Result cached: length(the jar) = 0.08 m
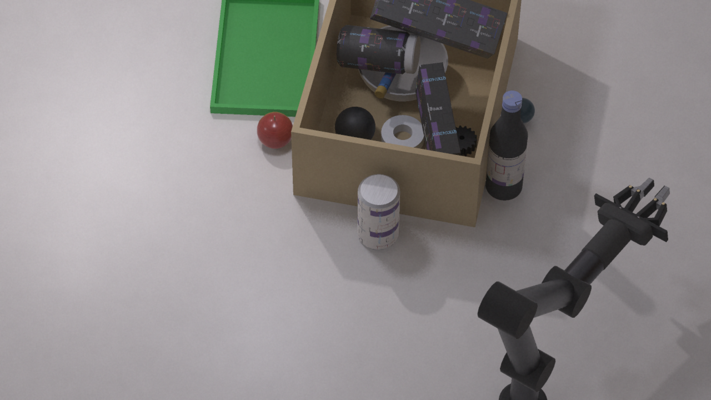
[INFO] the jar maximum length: 0.08 m
